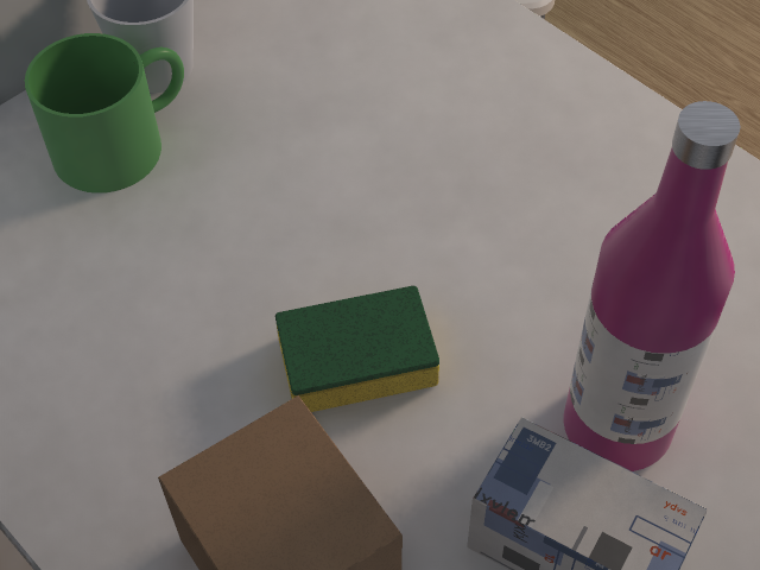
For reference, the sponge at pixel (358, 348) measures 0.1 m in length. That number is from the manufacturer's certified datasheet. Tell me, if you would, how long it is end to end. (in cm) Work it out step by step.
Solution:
Real size = 10.0 cm (as stated)
Answer: 10.0 cm
